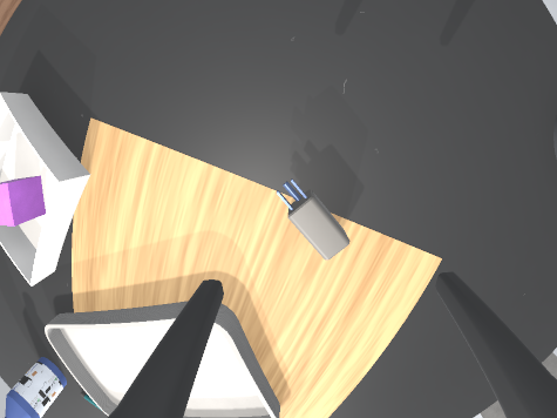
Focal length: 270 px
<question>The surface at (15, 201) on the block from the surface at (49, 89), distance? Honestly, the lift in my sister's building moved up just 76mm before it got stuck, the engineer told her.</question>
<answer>120mm.</answer>
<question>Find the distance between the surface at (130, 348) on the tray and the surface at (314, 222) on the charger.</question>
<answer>269mm.</answer>
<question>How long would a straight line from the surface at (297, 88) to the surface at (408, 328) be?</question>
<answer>247mm.</answer>
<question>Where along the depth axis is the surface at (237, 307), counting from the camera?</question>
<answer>237mm.</answer>
